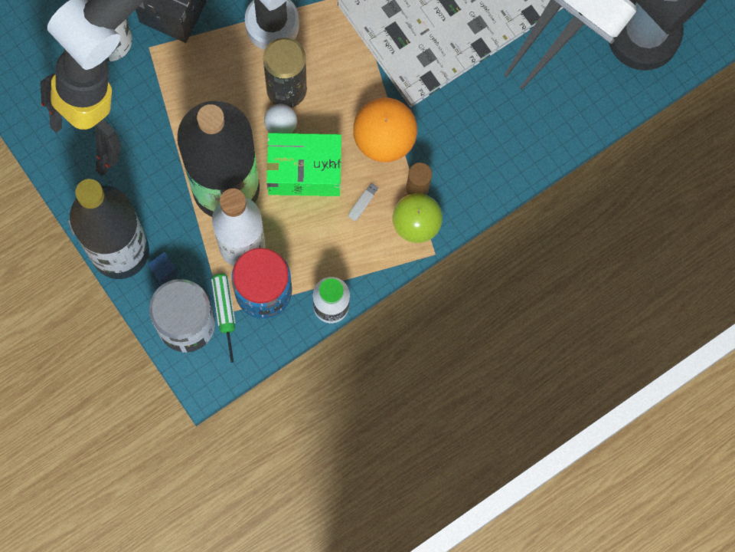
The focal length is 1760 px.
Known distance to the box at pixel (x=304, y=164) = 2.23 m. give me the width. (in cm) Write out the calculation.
Distance = 223.0 cm (from the question)
Opposite edges: (267, 164), (340, 165)
Size in pixels = sqrt((340 - 267)^2 + (165 - 164)^2) = 73 px
Real size = distance * size in pixels / focal length = 223.0 * 73 / 1760 = 9.2 cm
